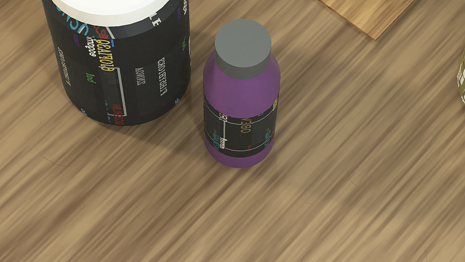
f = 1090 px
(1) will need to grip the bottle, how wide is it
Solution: 4.2 centimetres
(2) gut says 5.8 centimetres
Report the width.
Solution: 4.2 centimetres
